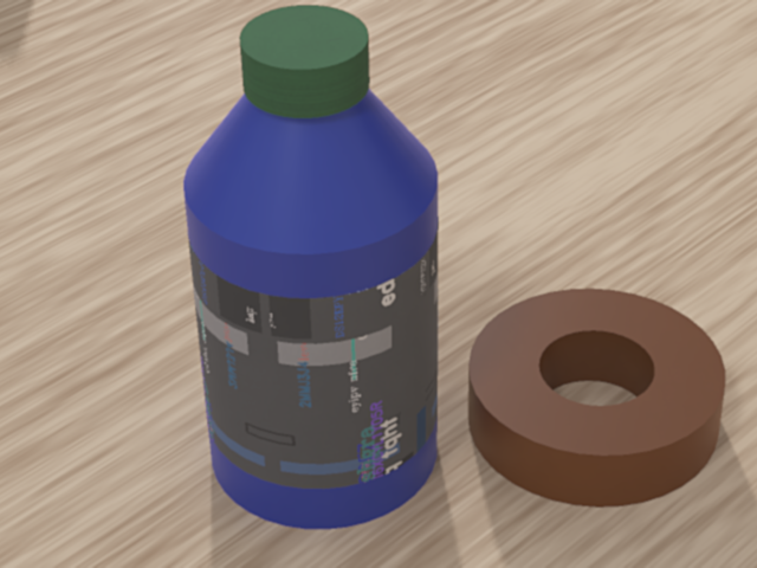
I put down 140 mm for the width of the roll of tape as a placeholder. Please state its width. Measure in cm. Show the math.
Depth ≈ 47.7 cm
Edges: (469, 394), (723, 401)
Span in pixels = √((723 - 469)² + (401 - 394)²) = 254 px
Focal length ≈ 1760 px
Actual span = depth × span in pixels / focal length = 47.7 × 254 / 1760 = 6.9 cm
